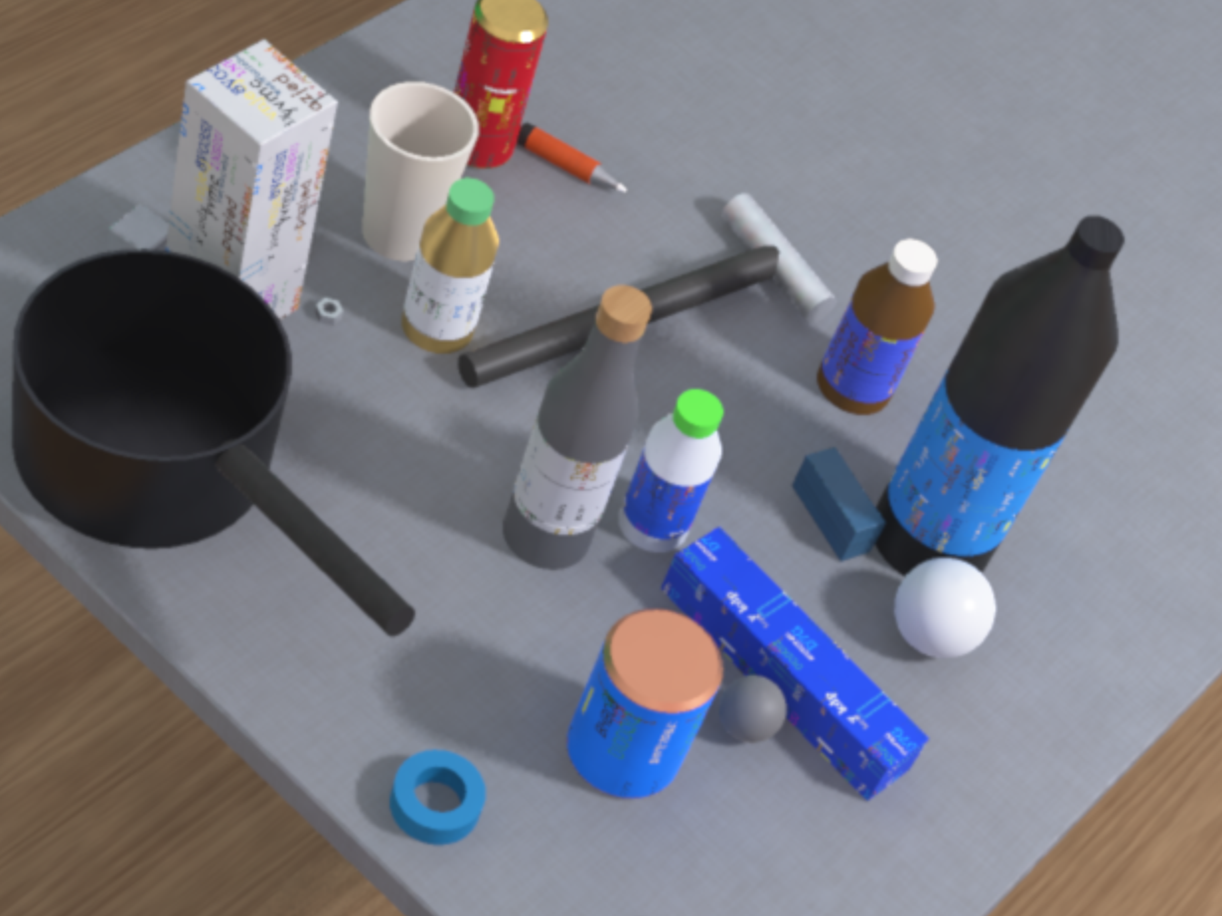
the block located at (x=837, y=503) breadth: 4 centimetres
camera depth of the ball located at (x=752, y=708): 155 centimetres
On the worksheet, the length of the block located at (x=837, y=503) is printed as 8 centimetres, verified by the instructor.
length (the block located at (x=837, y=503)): 8 centimetres
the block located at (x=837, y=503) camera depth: 170 centimetres
